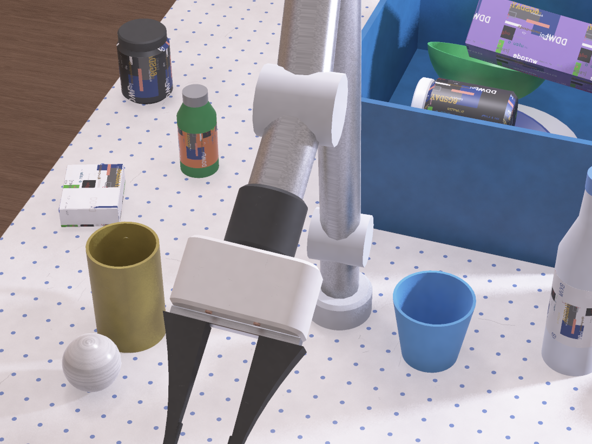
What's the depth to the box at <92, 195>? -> 1.47 metres
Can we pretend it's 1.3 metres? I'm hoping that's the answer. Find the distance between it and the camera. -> 1.47 metres
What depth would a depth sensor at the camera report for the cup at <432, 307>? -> 1.31 metres
